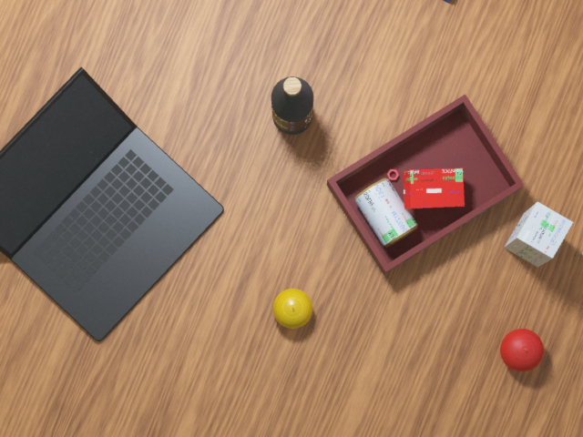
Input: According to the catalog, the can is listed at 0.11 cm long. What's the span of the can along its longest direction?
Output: I think there's been a mix-up: it looks like 0.11 m, not 0.11 cm.
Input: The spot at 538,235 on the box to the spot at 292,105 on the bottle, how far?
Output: 0.49 m
